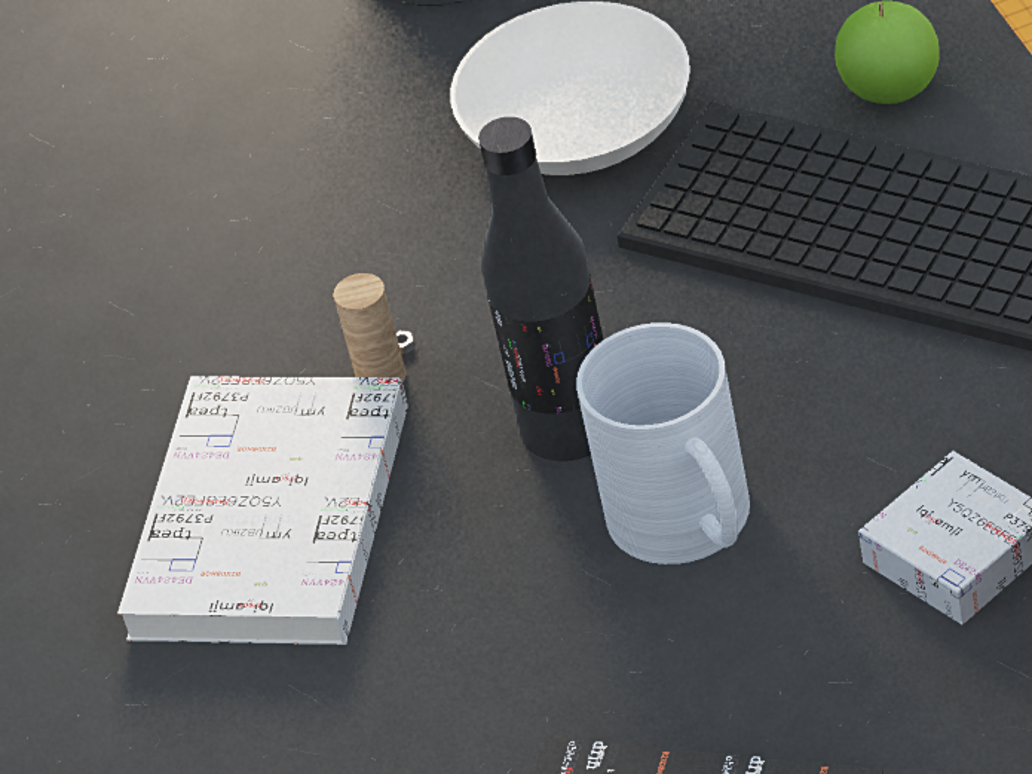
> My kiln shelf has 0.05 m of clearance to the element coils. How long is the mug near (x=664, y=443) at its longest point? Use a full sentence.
The longest visible dimension of the mug near (x=664, y=443) is 0.14 m.
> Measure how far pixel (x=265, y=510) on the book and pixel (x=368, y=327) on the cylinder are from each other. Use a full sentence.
In the real scene, pixel (x=265, y=510) on the book and pixel (x=368, y=327) on the cylinder are separated by 0.13 m, point to point.
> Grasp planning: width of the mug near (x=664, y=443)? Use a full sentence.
In reality, the mug near (x=664, y=443) is 0.08 m wide.
